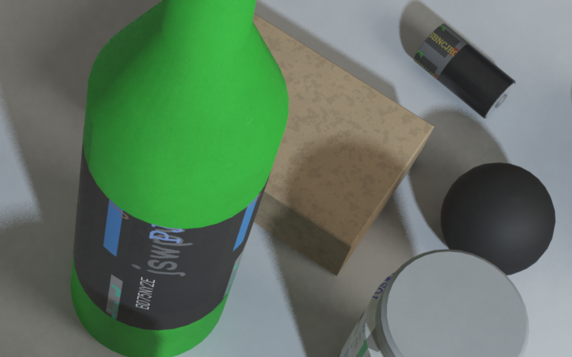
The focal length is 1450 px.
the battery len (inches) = 2.1
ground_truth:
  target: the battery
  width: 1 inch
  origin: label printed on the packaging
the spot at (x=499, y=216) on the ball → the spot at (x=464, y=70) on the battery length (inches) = 4.1
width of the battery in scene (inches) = 1
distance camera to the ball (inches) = 27.3
